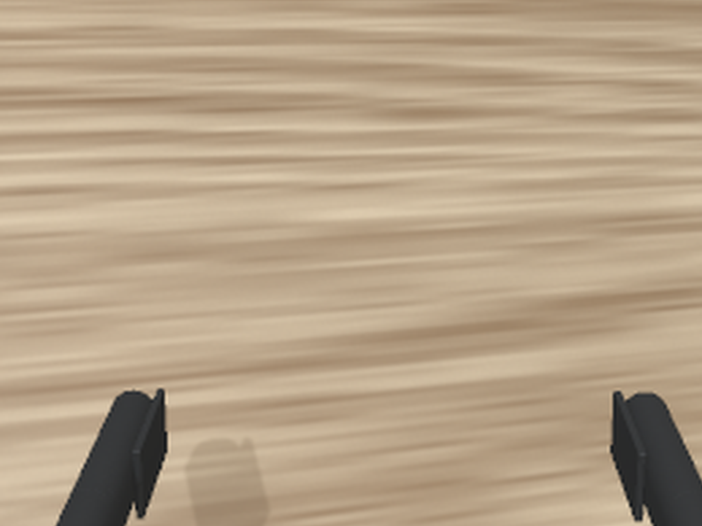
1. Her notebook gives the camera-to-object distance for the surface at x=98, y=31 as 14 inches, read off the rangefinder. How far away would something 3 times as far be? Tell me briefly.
That would be 42 inches.
